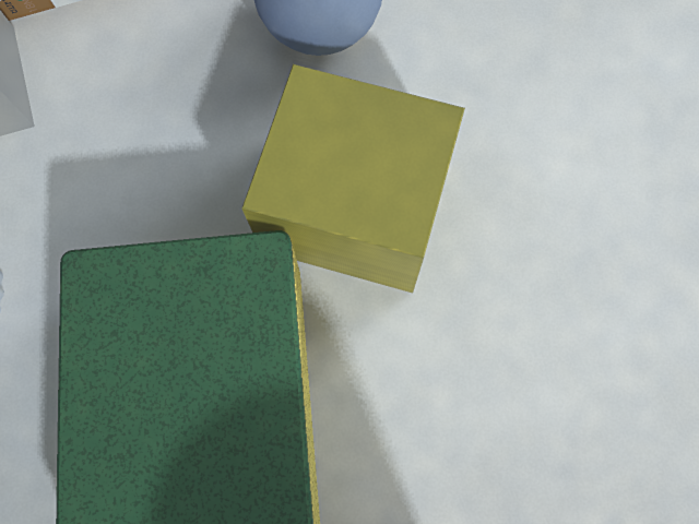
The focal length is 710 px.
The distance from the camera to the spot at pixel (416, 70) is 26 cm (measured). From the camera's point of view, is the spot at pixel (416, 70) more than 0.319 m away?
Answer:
No
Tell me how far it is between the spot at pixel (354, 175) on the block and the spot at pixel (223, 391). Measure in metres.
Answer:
0.07 m
